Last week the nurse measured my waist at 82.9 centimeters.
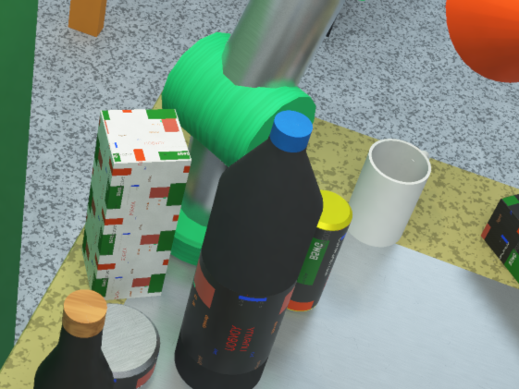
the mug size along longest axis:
12 centimeters
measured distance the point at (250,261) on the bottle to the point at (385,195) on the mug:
30.7 centimeters
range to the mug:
109.8 centimeters
